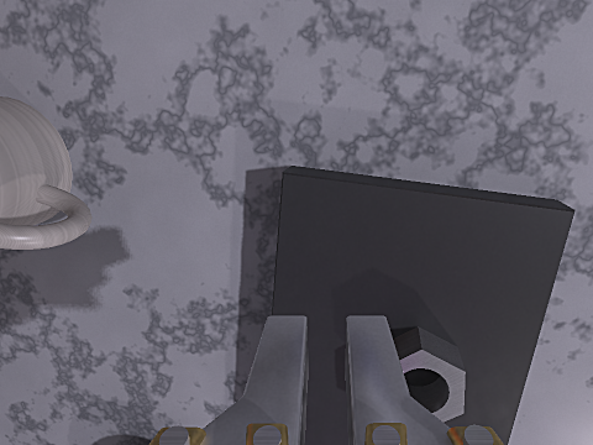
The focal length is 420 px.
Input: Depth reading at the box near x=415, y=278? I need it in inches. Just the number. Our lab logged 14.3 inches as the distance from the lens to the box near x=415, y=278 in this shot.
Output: 14.3
